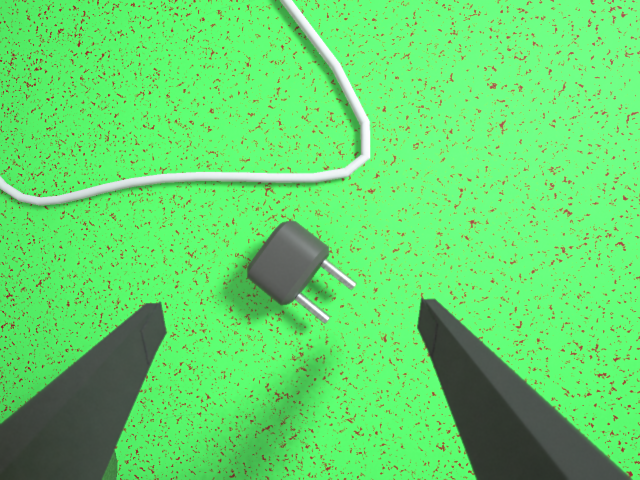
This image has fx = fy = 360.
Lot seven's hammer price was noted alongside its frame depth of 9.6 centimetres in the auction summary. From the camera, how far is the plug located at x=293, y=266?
15 centimetres
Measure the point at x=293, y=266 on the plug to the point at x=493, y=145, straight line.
10.1 centimetres
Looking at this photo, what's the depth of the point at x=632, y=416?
15.1 centimetres
